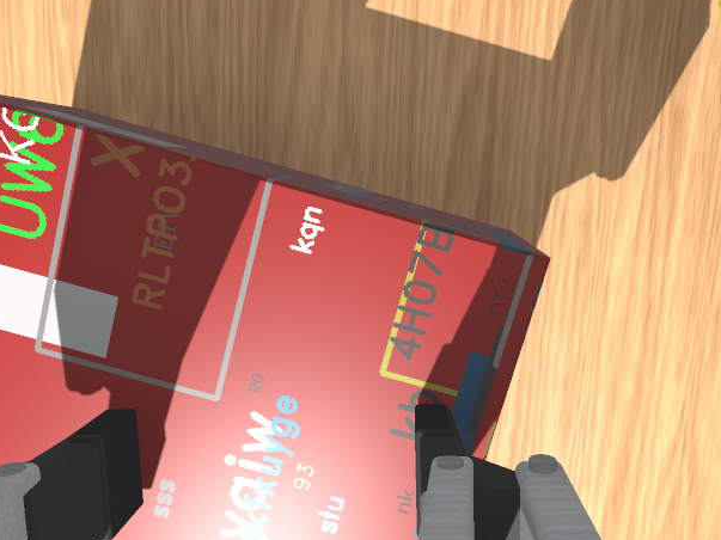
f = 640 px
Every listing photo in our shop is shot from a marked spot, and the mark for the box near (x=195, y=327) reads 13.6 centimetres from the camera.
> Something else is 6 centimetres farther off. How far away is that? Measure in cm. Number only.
19.6
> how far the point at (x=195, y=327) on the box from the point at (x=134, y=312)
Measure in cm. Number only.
1.3
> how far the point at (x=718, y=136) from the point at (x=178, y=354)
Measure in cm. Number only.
15.4
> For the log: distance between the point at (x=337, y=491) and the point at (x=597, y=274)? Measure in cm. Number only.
9.8
